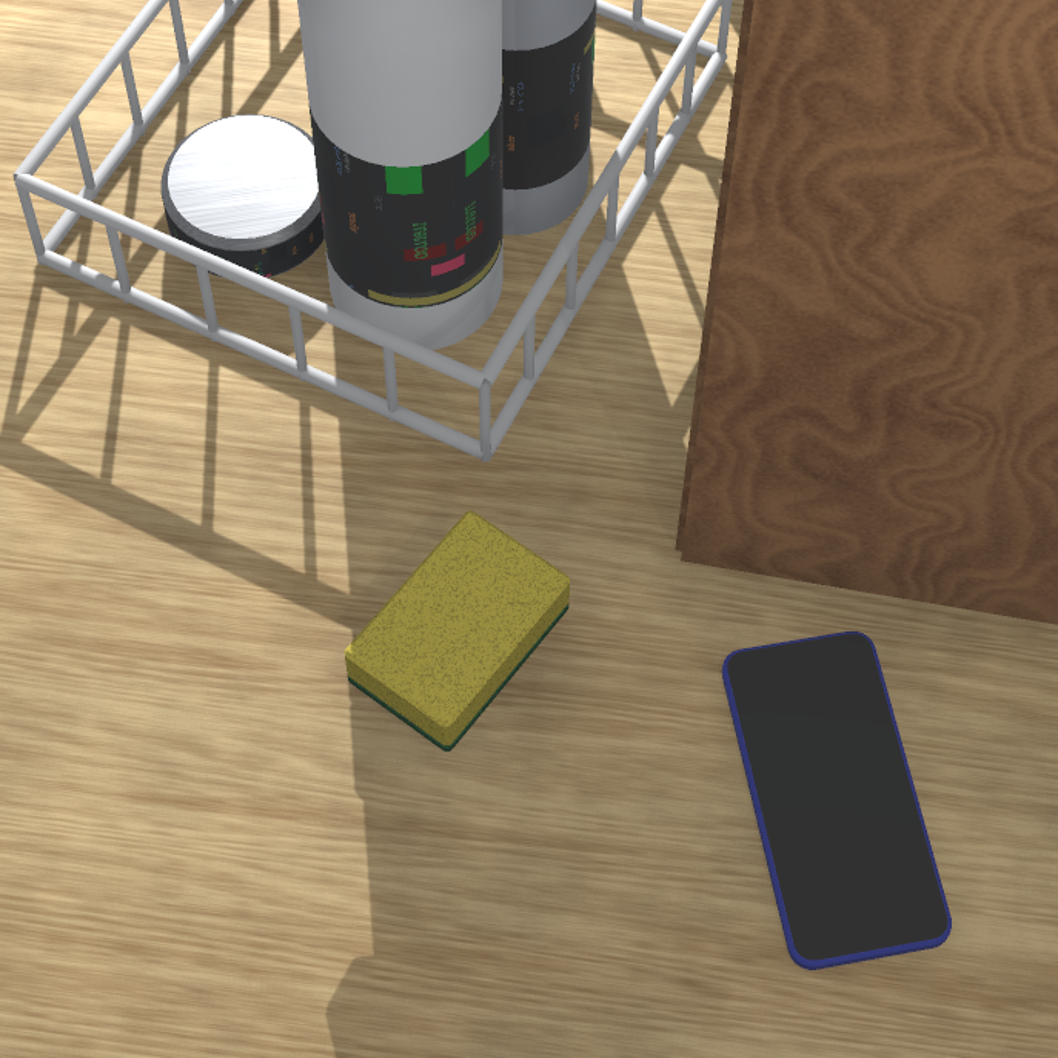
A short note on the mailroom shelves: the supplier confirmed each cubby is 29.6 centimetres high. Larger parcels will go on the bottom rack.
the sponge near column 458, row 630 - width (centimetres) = 6.5
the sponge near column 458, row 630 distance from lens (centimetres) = 106.9
